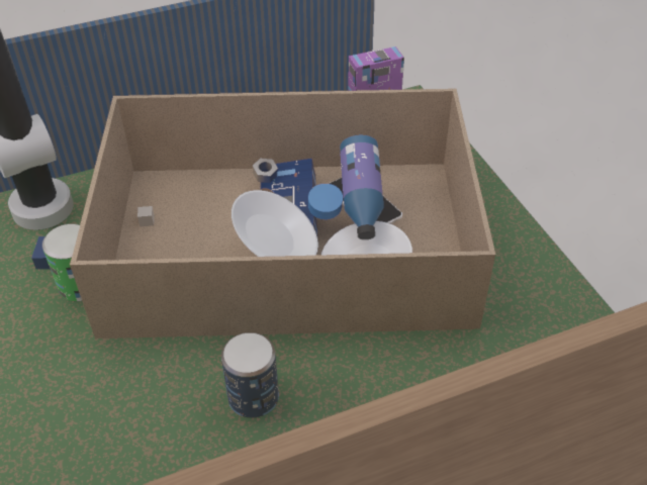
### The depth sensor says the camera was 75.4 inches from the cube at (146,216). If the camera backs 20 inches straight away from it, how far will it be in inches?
95.4 inches

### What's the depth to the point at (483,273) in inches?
62.8 inches

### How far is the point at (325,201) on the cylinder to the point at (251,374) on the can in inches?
20.1 inches

